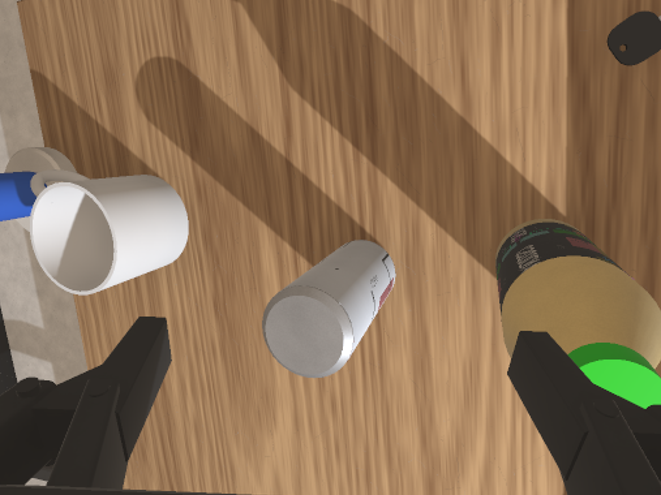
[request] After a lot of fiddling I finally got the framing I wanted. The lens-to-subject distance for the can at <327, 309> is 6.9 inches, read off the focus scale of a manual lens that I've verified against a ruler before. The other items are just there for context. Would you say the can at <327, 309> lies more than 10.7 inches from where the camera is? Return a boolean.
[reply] False
